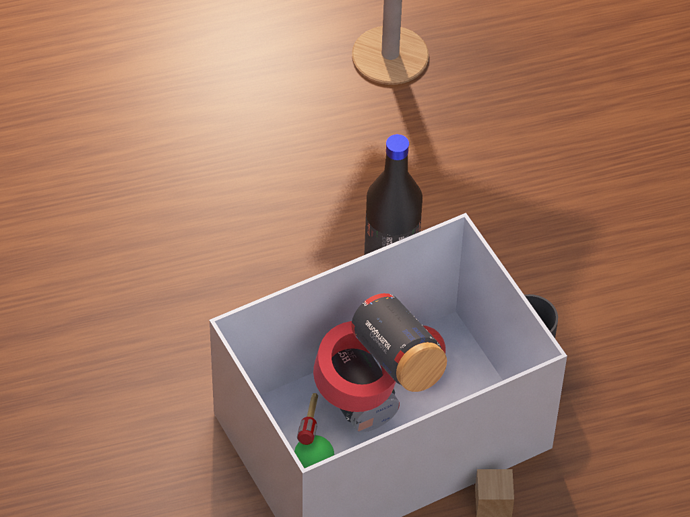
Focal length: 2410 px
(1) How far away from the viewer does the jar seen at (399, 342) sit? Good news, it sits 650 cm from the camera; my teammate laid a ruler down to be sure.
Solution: 650 cm
